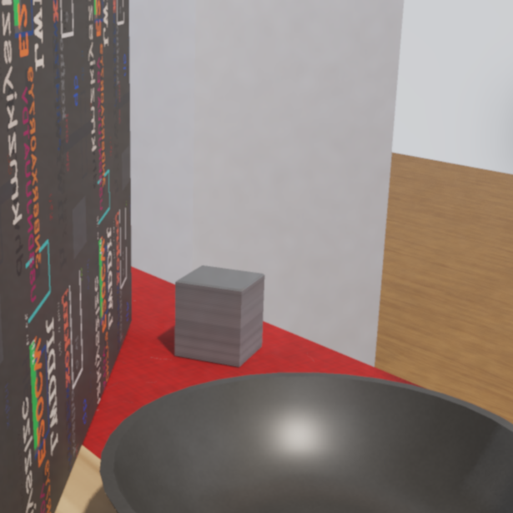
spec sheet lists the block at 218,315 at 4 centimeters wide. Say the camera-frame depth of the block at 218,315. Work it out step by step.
True size = 4.0 cm (from the question)
Edge pixels: (175, 314), (262, 318)
Size in pixels = sqrt((262 - 175)^2 + (318 - 314)^2) = 87 px
Focal length: about 950 px
Depth = focal length * true size / size in pixels = 950 * 4.0 / 87 = 43.7 cm
